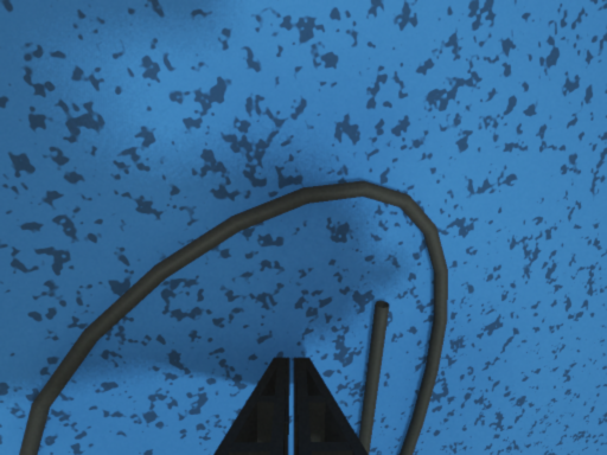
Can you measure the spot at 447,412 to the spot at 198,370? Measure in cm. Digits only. 9.5
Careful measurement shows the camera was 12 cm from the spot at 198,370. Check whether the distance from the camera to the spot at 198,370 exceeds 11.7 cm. Yep
